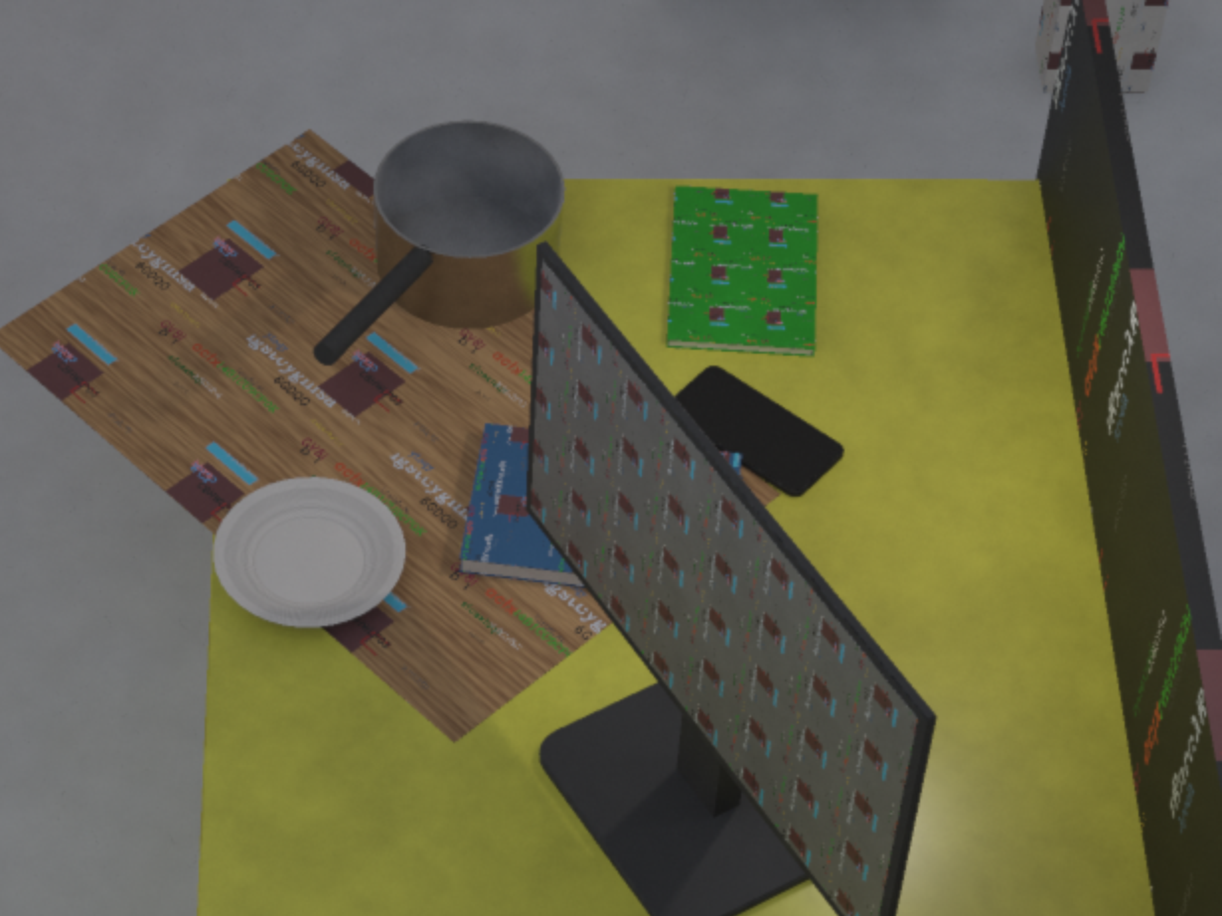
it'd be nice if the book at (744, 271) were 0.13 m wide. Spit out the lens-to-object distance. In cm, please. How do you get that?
True size ≈ 12.9 cm
Endpoints: (672, 267), (815, 274)
Size in pixels = √((815 - 672)² + (274 - 267)²) = 143 px
Focal length ≈ 3510 px
Distance from the camera = focal length × true size / size in pixels = 3510 × 12.9 / 143 = 316.6 cm
